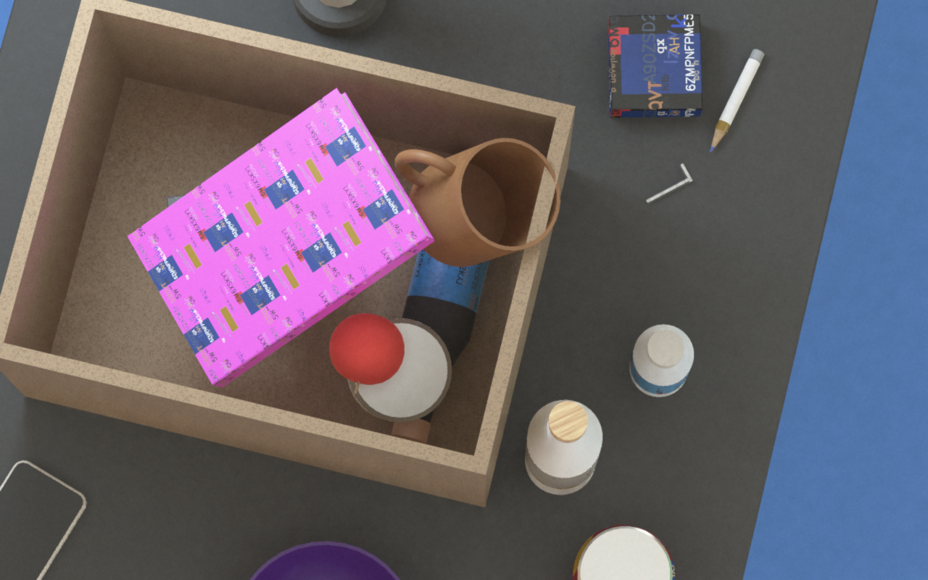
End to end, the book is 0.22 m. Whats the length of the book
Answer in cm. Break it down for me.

True size = 22.0 cm (from the question)
So the length is 22.0 cm.
